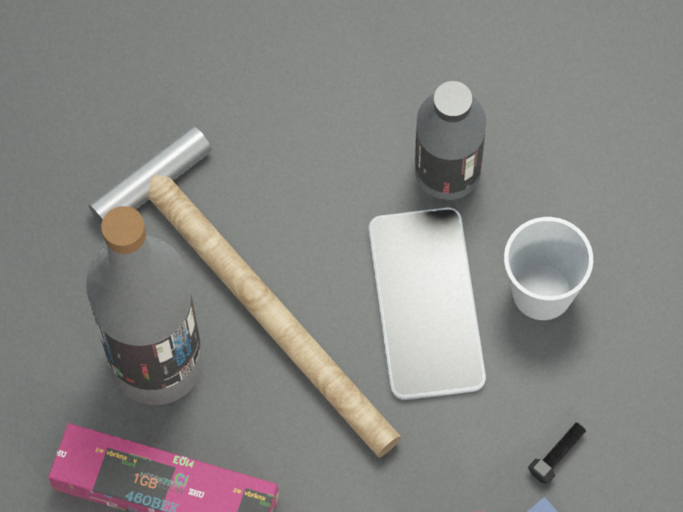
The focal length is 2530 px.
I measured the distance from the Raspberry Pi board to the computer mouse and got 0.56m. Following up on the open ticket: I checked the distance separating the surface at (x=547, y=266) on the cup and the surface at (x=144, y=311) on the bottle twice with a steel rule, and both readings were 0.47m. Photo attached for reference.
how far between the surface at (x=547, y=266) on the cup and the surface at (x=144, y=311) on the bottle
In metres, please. The direct distance between the surface at (x=547, y=266) on the cup and the surface at (x=144, y=311) on the bottle works out to 0.47m.
